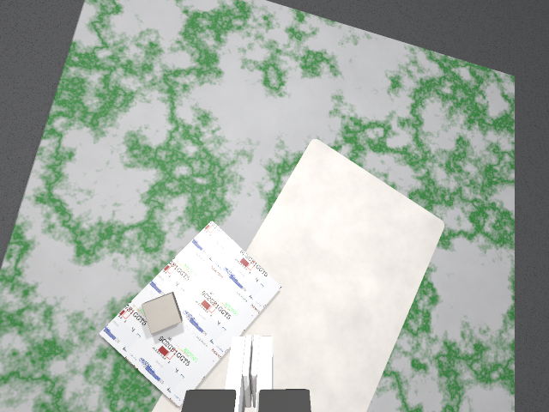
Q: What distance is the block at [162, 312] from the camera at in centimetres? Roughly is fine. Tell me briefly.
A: The depth of the block at [162, 312] is 37 cm.
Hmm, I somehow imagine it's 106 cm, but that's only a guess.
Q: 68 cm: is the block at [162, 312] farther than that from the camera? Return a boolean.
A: False
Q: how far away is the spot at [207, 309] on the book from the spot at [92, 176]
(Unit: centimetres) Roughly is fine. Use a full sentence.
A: The Euclidean distance from the spot at [207, 309] on the book to the spot at [92, 176] measures 21 cm.
